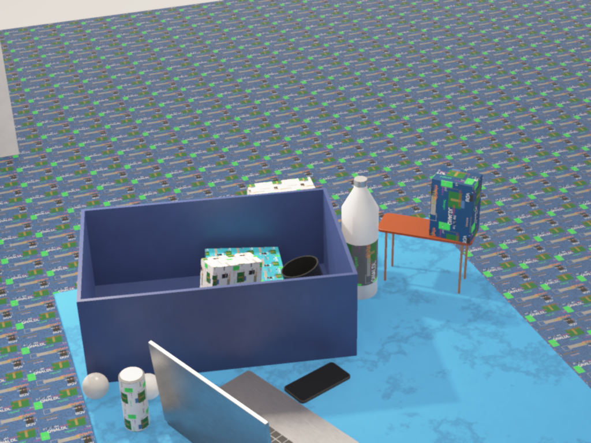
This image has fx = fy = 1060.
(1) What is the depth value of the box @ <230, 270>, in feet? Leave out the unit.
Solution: 7.9
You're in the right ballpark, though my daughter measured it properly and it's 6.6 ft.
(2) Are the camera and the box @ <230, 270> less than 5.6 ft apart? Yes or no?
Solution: no
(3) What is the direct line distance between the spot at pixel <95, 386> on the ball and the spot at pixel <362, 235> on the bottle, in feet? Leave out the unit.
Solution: 1.9
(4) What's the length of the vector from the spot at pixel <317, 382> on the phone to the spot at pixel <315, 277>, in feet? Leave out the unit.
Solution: 0.6
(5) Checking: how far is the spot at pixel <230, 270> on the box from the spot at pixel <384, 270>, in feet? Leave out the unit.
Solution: 1.2
